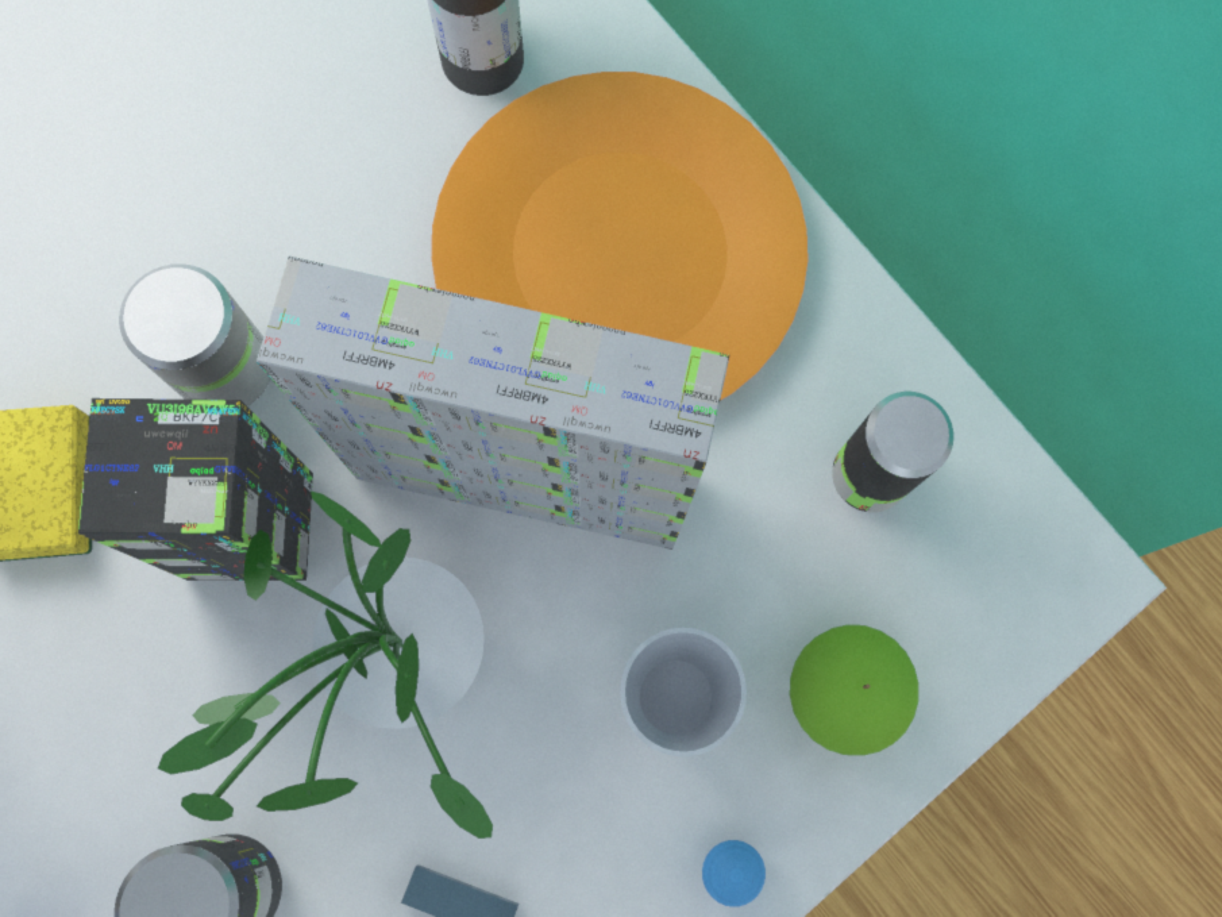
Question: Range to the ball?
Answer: about 0.876 meters

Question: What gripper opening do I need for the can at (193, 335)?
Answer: about 0.061 meters

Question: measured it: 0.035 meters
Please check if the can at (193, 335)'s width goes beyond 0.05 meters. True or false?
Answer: false

